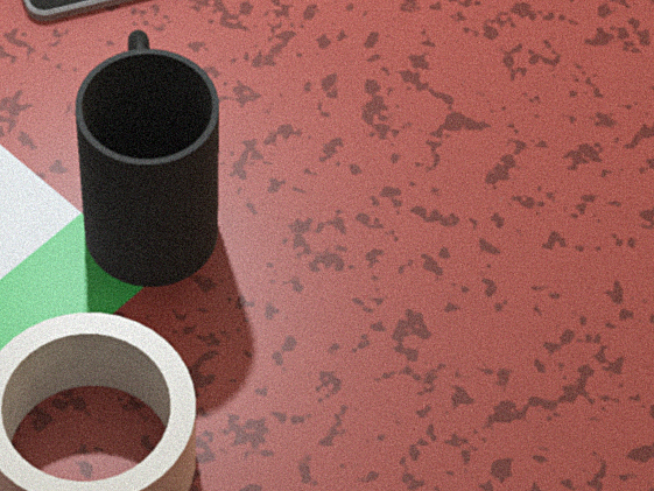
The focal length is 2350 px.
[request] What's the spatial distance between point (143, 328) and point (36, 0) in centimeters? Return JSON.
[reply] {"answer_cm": 23.6}
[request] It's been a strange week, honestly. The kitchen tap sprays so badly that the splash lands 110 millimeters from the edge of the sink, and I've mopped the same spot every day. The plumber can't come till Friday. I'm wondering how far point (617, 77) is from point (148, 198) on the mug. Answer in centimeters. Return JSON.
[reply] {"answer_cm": 28.2}
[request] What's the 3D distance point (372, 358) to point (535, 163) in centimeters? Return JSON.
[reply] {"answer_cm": 14.3}
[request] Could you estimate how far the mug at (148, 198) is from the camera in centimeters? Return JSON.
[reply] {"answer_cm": 107.7}
